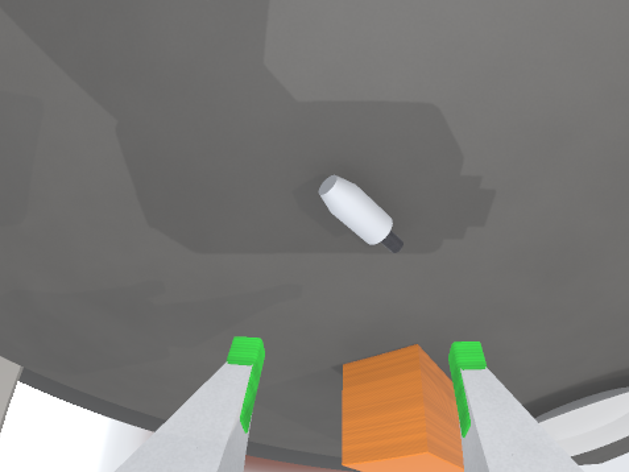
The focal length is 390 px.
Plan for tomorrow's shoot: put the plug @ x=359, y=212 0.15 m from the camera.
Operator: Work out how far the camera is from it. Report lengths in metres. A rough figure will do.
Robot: about 0.12 m
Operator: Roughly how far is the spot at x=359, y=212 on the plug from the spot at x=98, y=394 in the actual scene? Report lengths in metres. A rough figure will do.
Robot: about 0.31 m
